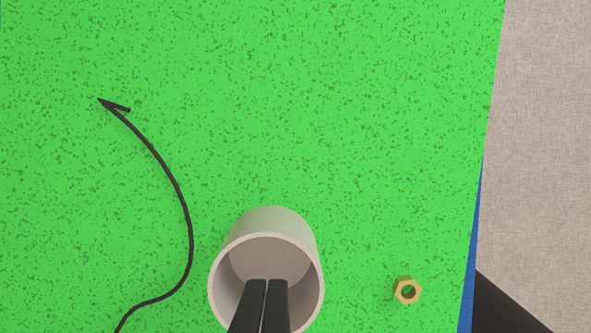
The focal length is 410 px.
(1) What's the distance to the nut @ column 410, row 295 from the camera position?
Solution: ~33.4 centimeters
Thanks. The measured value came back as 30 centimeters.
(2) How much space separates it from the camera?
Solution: 30 centimeters
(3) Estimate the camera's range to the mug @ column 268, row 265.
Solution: ~29.7 centimeters
